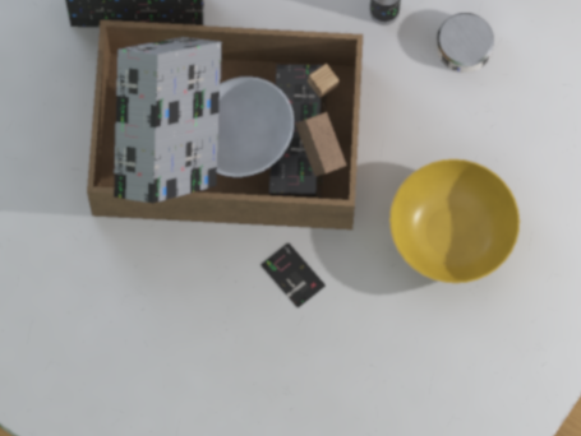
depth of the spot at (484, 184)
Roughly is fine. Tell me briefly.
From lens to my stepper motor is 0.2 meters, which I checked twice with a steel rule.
Close to 4.2 meters.
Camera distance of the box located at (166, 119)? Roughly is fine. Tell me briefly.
About 4 meters.
